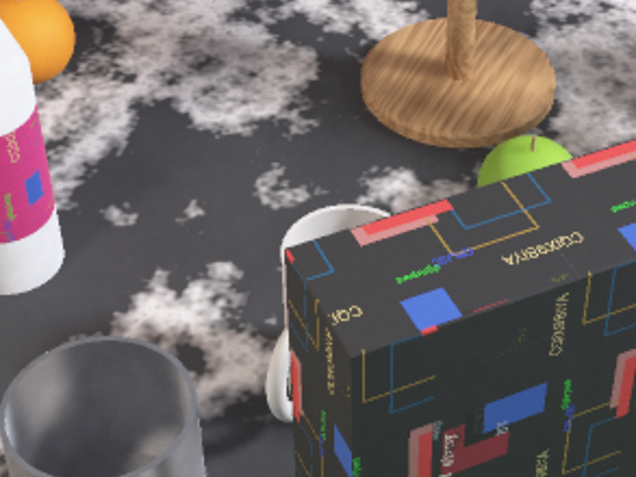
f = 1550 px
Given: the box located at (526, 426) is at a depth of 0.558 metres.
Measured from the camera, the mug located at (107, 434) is 0.805 metres away.
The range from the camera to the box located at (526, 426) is 0.558 metres.
